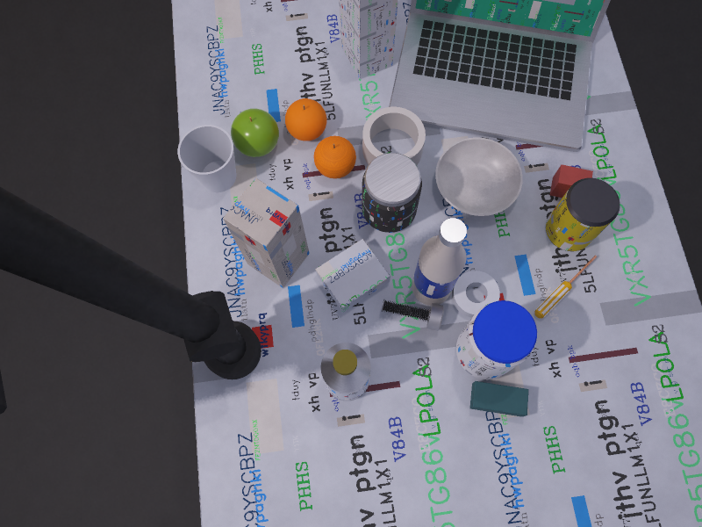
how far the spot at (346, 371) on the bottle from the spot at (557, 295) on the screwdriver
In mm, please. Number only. 359
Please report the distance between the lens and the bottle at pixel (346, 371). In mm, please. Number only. 755
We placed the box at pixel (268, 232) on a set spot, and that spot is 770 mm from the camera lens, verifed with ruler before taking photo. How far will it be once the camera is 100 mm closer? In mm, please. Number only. 670
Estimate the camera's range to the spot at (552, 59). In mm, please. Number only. 1048
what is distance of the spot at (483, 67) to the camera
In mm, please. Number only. 1044
